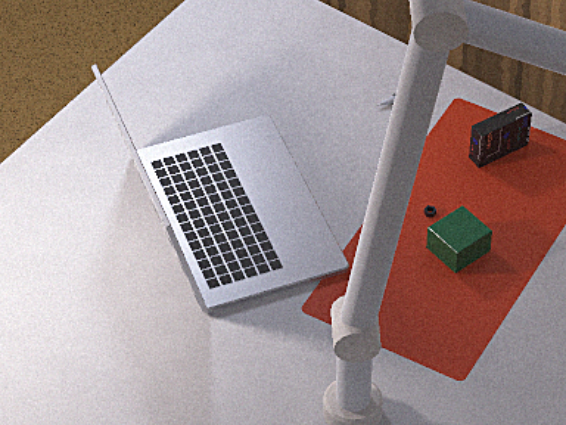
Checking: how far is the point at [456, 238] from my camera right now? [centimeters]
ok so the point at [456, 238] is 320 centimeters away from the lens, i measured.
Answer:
320cm.
